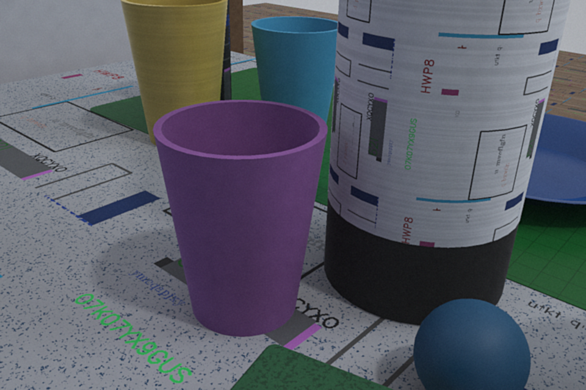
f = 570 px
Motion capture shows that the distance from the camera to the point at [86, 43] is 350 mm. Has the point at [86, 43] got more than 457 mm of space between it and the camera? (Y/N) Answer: N
